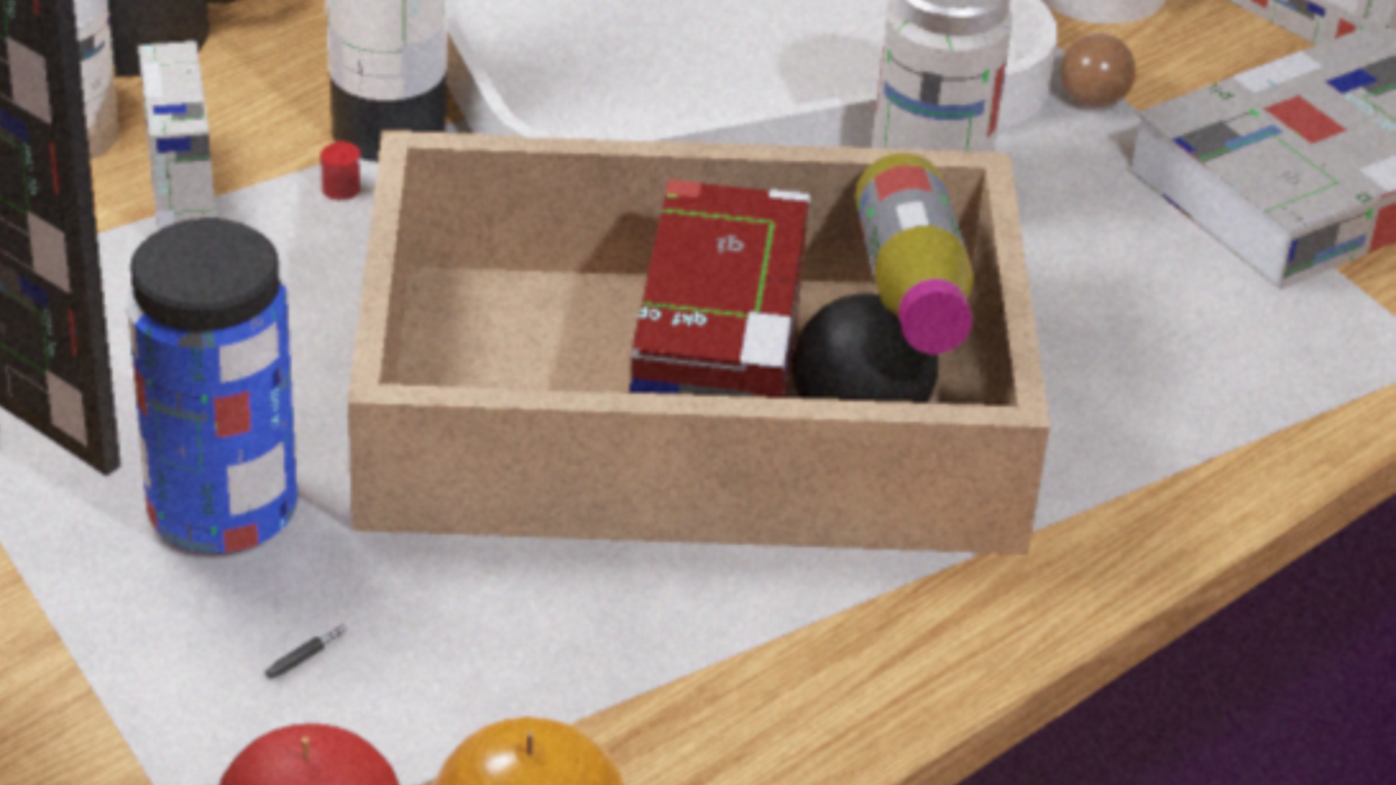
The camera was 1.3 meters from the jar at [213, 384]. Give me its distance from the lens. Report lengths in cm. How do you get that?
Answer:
Depth ≈ 130.0 cm (your figure)
There's nothing to calculate: the depth is 130.0 cm.
